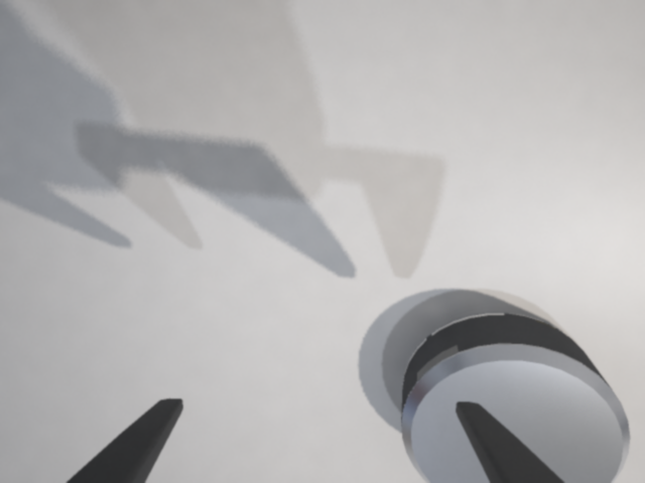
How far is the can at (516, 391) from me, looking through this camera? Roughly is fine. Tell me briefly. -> Depth: 15cm.
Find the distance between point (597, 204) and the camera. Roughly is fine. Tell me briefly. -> 16cm from the camera.
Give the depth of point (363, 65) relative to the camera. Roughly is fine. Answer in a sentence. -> I'd say 16cm.
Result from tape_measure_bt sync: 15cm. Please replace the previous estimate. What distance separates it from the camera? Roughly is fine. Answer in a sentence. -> You said it's 15cm.
